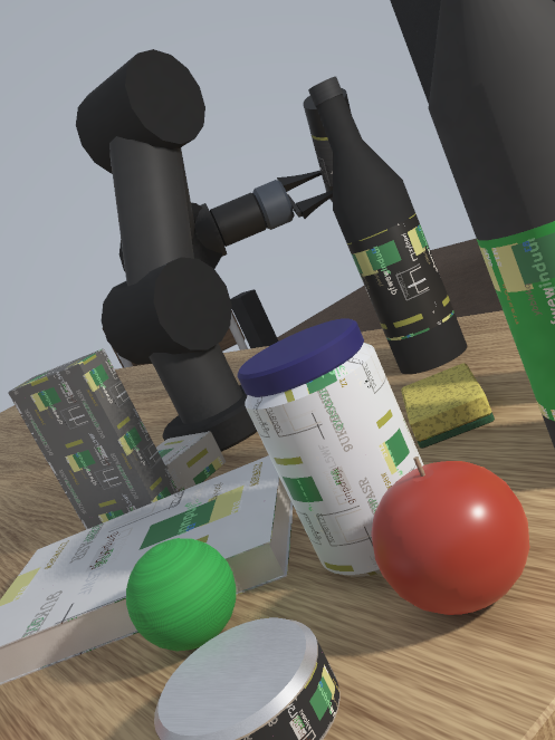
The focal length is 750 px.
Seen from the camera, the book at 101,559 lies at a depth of 587 mm.
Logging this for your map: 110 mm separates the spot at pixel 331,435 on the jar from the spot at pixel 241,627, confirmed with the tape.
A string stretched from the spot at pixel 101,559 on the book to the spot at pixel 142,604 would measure 166 mm.
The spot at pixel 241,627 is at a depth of 373 mm.
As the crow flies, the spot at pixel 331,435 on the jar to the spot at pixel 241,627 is 110 mm.
